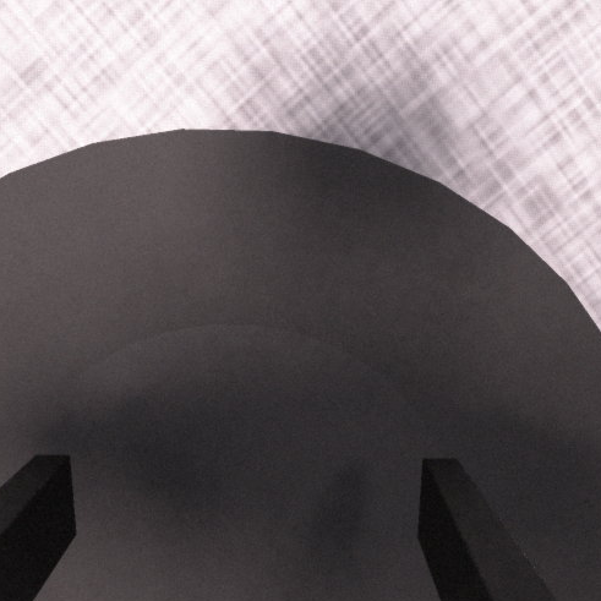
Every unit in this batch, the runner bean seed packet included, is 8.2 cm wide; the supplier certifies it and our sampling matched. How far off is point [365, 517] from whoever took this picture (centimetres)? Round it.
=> about 17 cm
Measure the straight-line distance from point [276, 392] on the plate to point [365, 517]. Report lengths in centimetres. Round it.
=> about 5 cm
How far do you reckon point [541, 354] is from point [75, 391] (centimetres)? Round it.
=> about 14 cm
